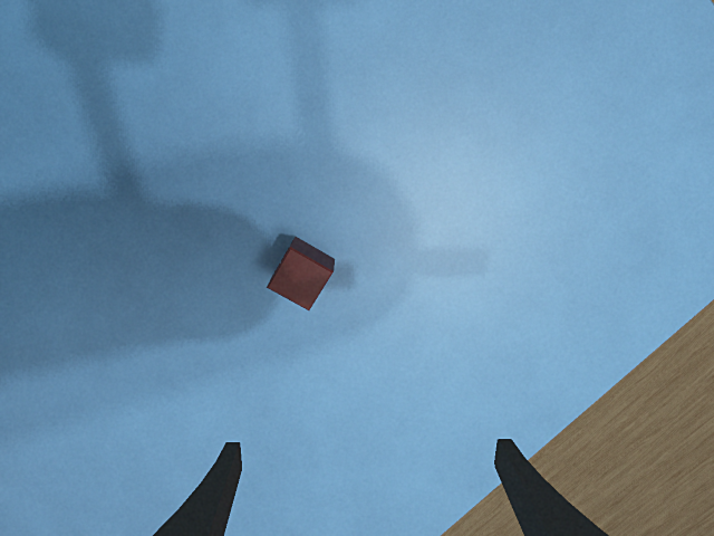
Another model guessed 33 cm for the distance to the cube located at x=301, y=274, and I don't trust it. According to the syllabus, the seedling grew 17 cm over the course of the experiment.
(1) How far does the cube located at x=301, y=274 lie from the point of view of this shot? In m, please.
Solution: 0.298 meters
